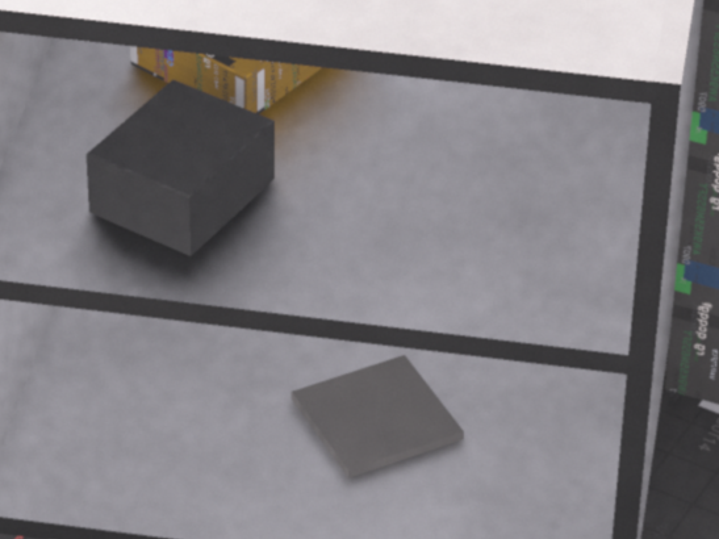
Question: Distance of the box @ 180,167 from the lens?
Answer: 5 ft

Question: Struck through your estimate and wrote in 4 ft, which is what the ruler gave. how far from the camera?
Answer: 4 ft

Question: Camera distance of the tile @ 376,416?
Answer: 4 ft

